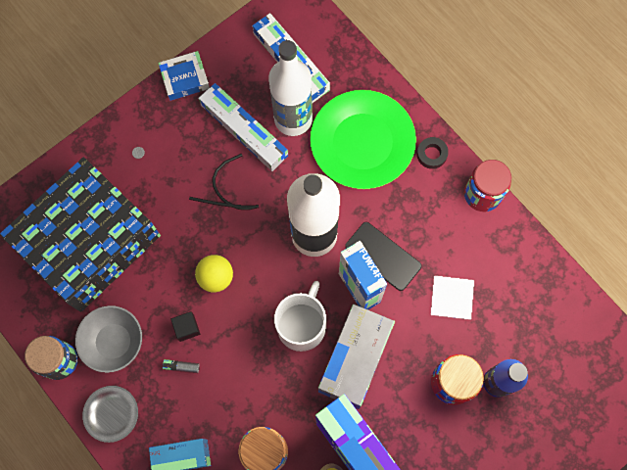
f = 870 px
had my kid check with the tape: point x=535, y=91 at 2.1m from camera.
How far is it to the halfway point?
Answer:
It works out to 1.05m.
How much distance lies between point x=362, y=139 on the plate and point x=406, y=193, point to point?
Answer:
It comes to 0.11m.
